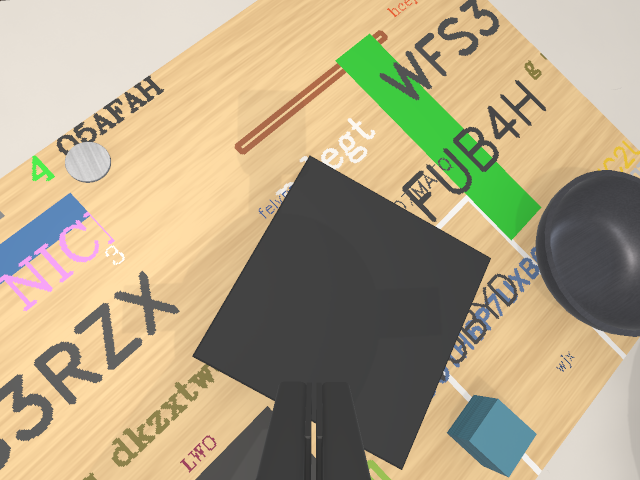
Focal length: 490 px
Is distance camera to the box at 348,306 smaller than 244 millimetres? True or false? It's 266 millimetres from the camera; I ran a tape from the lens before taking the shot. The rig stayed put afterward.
False.

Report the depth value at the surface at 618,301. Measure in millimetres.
318

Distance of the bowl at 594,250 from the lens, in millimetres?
328

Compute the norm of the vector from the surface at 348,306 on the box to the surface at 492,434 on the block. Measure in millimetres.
104

